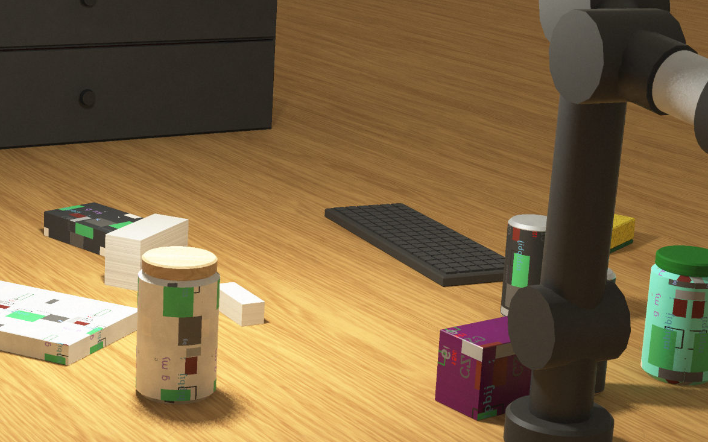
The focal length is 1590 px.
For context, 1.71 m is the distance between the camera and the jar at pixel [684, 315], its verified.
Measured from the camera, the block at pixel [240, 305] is 1.84 m away.
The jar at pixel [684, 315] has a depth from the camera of 1.71 m.
